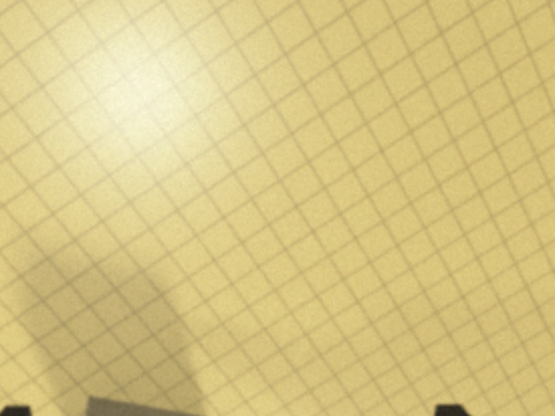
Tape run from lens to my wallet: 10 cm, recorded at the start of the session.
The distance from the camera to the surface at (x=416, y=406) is 25 cm.
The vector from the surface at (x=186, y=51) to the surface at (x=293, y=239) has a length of 7 cm.
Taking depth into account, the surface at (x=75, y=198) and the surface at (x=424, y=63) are 12 cm apart.
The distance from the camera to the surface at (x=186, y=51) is 19 cm.
